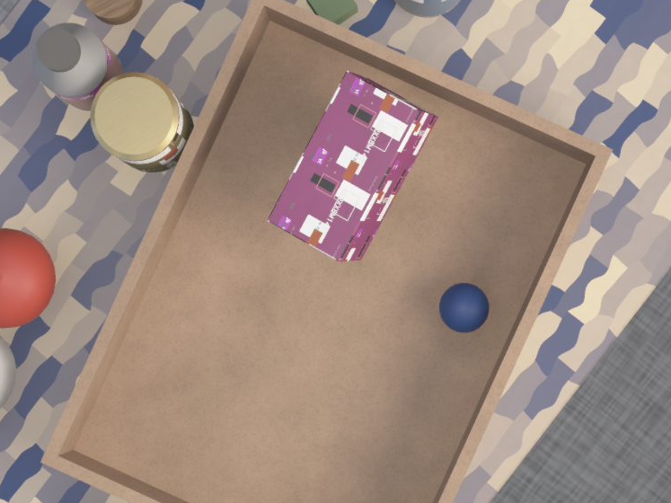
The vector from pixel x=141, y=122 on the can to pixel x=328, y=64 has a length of 19 cm.
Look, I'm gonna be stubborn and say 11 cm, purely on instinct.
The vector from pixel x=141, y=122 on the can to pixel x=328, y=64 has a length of 19 cm.
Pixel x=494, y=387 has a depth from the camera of 146 cm.
